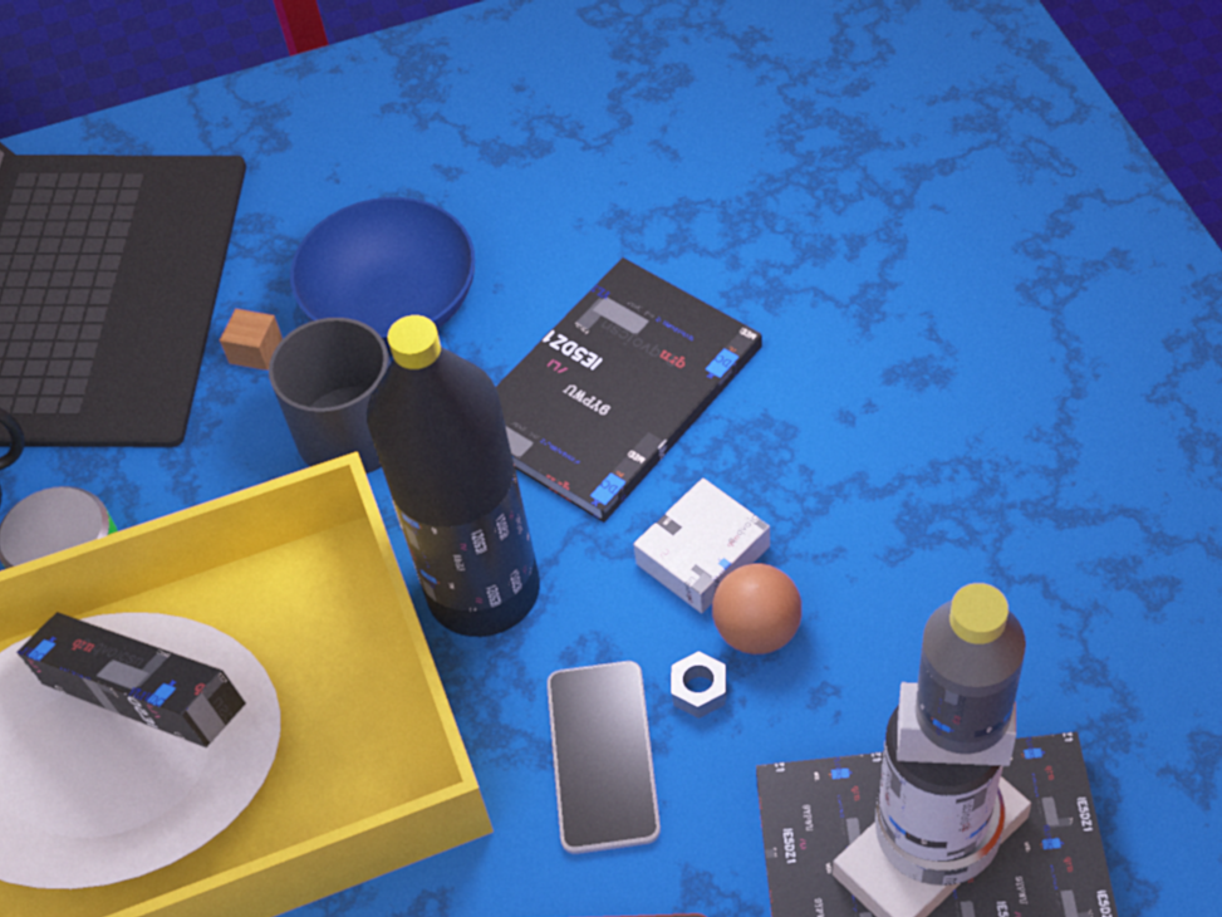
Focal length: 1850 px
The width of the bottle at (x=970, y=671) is 5.4 centimetres.
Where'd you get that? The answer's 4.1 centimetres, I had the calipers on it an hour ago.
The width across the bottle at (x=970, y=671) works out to 4.1 centimetres.
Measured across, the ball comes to 4.8 centimetres.
